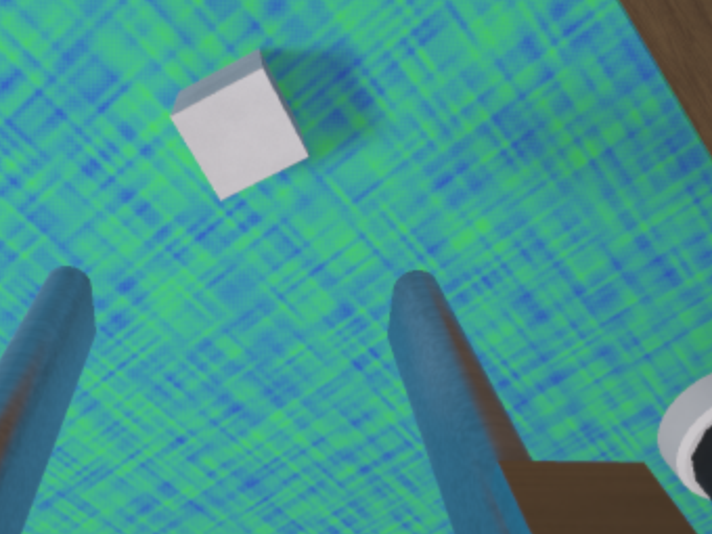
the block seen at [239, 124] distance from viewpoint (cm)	23
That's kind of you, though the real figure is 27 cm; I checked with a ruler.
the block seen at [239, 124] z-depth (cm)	27
